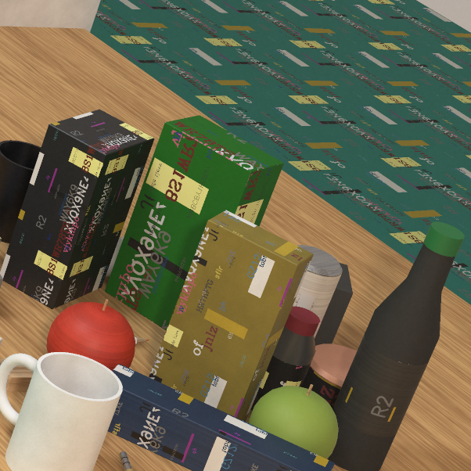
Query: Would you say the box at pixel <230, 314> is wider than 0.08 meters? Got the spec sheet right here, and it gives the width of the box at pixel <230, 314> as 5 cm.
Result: no
